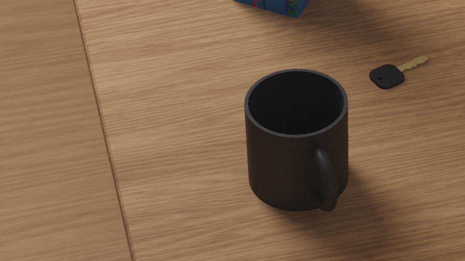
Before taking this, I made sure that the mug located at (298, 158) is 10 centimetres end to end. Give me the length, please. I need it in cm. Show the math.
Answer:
Physical span = 10.0 cm (given)
There's nothing to calculate: the length is 10.0 cm.
